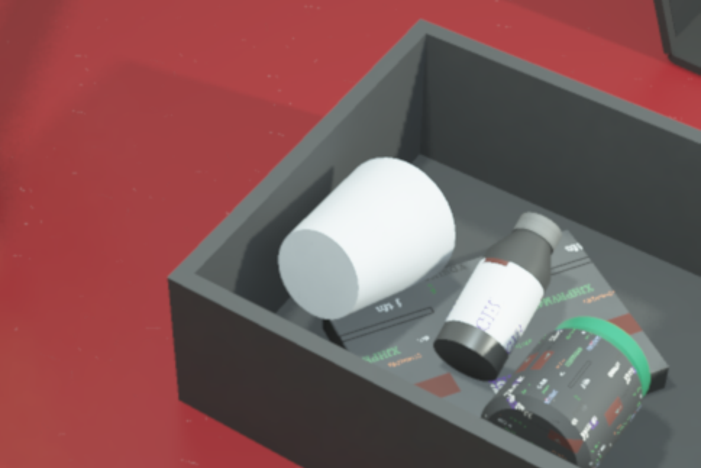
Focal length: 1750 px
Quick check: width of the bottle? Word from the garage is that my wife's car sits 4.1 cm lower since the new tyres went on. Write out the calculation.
Distance from the camera ≈ 111.8 cm
Opposite edges: (470, 276), (533, 312)
Span in pixels = sqrt((533 - 470)^2 + (312 - 276)^2) = 73 px
Physical span = distance from the camera * span in pixels / focal length = 111.8 * 73 / 1750 = 4.7 cm
